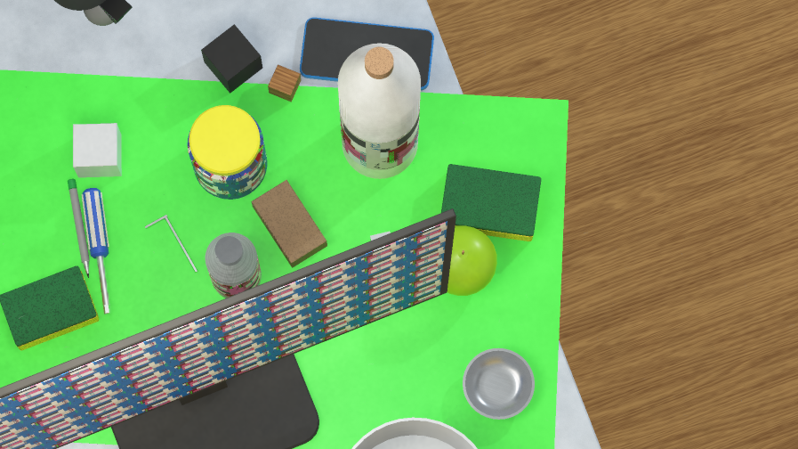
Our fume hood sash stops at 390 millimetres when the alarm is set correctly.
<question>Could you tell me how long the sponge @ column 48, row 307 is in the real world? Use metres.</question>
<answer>0.1 meters</answer>
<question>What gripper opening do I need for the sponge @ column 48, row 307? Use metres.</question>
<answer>0.07 meters</answer>
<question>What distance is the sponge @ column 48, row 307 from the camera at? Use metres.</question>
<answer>2.7 meters</answer>
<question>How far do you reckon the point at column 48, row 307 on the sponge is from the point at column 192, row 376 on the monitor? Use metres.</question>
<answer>0.27 meters</answer>
